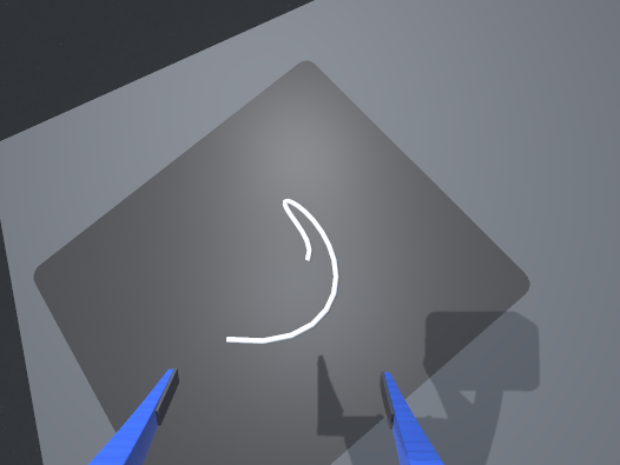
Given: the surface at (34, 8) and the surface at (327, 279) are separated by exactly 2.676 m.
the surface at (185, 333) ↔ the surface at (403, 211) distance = 0.32 m
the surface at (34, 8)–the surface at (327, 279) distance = 2.676 m
